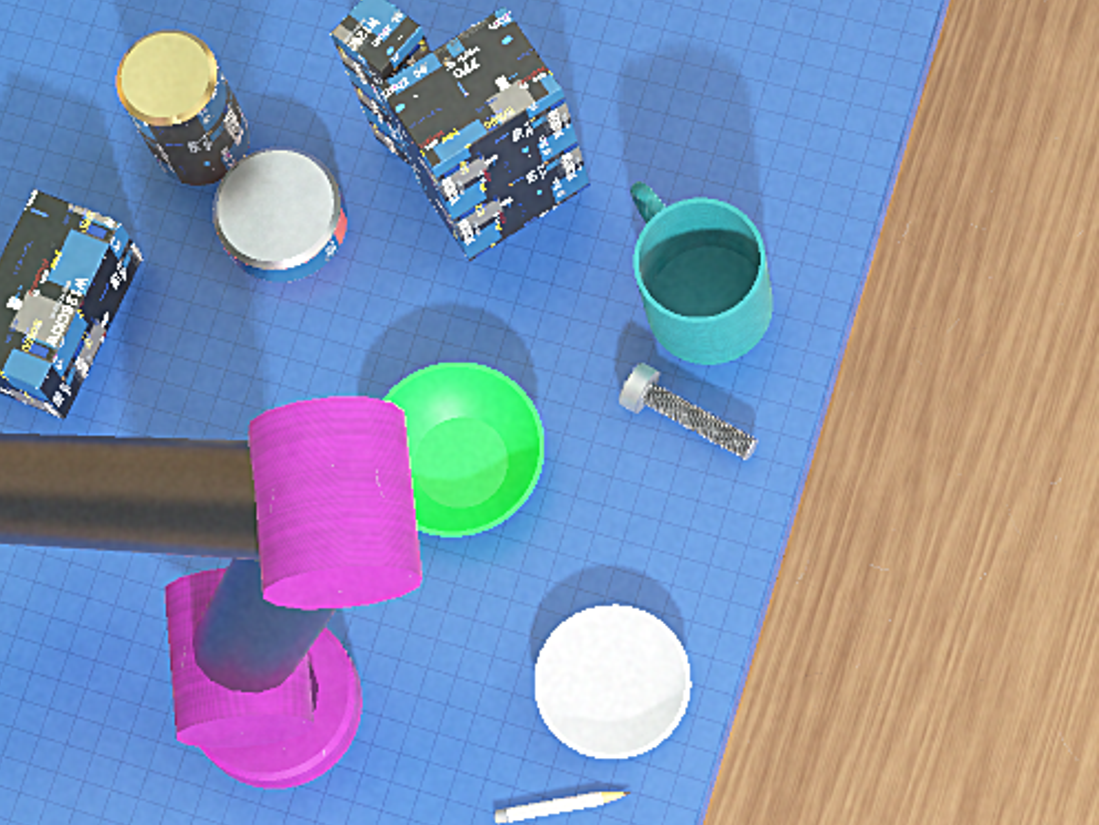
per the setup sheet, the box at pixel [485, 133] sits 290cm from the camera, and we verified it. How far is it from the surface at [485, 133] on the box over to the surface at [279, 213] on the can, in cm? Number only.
27
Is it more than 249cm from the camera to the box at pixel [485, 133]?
yes
